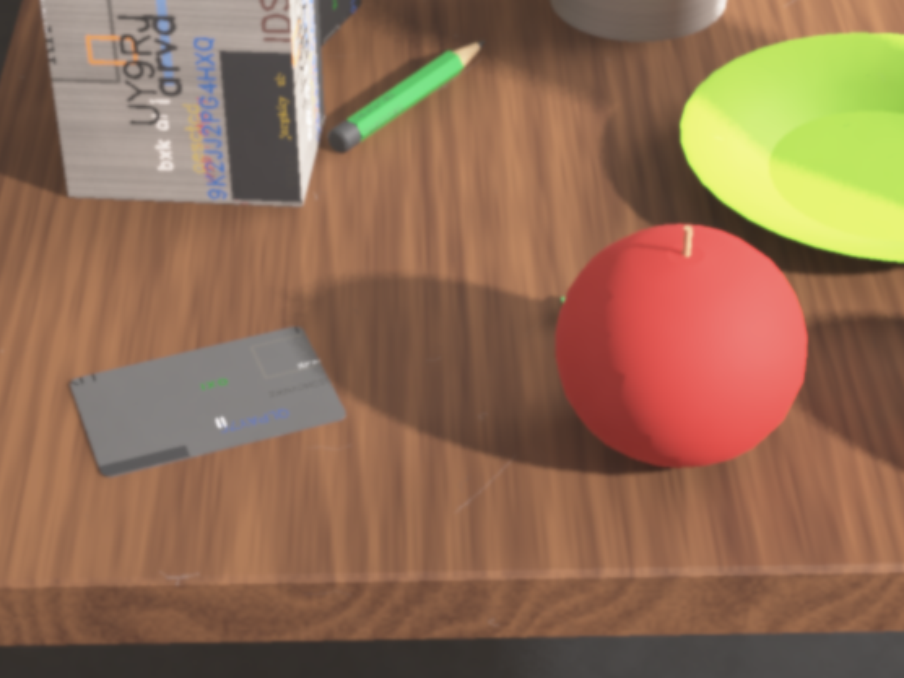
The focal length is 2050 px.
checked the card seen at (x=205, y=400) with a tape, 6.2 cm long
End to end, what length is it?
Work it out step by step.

Actual span = 6.2 cm (as stated)
There's nothing to calculate: the length is 6.2 cm.
